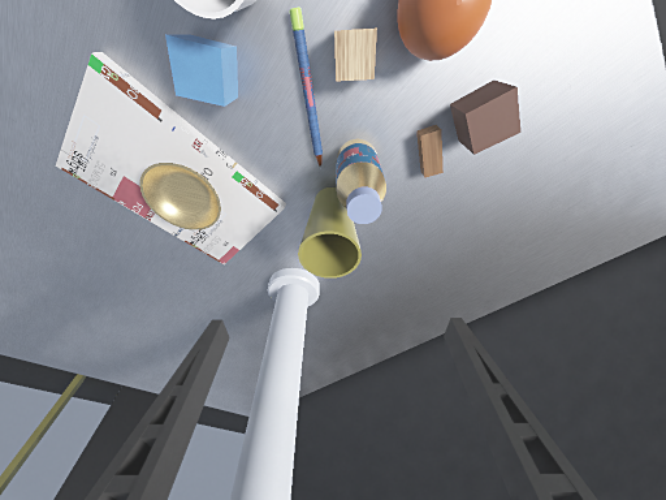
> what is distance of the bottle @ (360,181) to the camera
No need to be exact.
The bottle @ (360,181) is at a depth of 22 centimetres.
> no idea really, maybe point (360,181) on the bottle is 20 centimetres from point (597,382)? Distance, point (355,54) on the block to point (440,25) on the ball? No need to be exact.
Measured point to point, point (355,54) on the block and point (440,25) on the ball are 7 centimetres apart.
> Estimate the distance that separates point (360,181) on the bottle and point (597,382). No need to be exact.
A string stretched from point (360,181) on the bottle to point (597,382) would measure 45 centimetres.
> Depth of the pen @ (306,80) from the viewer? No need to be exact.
The depth of the pen @ (306,80) is 24 centimetres.
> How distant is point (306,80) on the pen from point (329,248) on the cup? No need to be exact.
Measured in 3D, the distance from point (329,248) on the cup to point (306,80) on the pen is 18 centimetres.
